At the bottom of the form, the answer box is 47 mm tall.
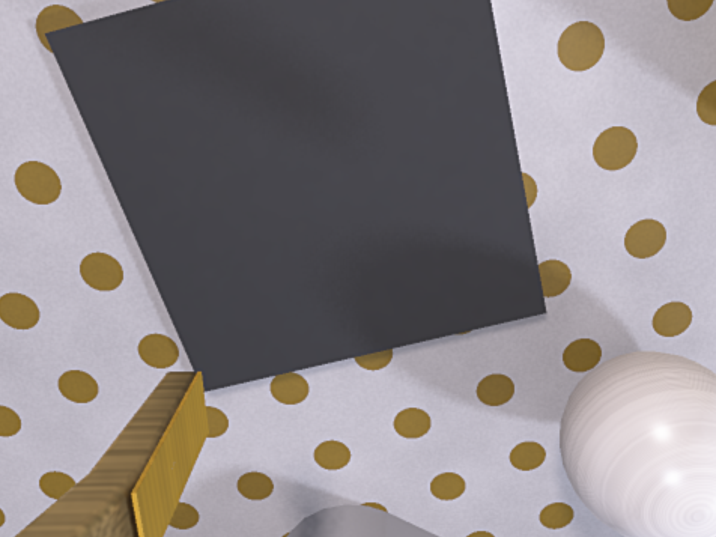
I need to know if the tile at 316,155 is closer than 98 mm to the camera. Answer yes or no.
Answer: No
